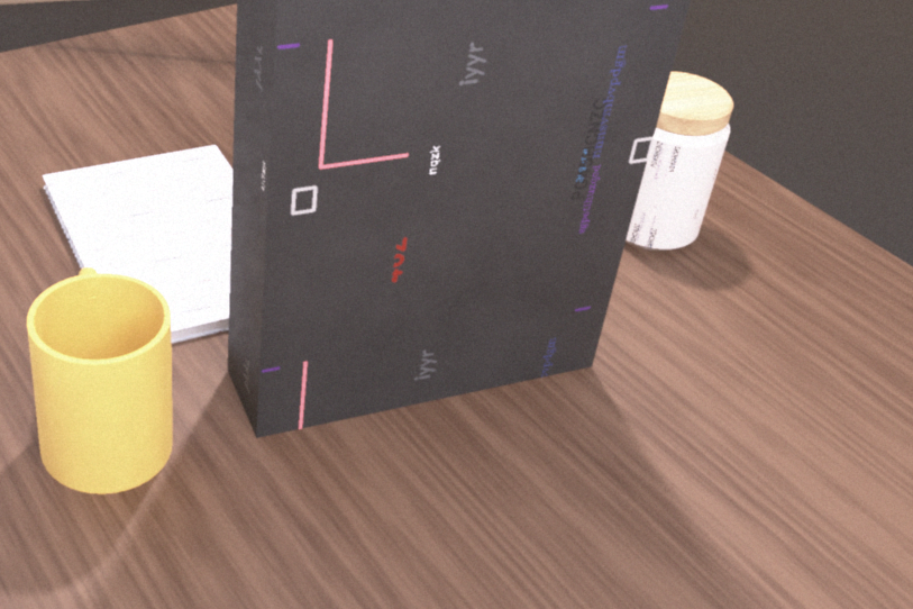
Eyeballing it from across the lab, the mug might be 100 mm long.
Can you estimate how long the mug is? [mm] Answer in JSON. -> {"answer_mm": 110}
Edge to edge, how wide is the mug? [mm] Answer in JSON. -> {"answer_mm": 66}
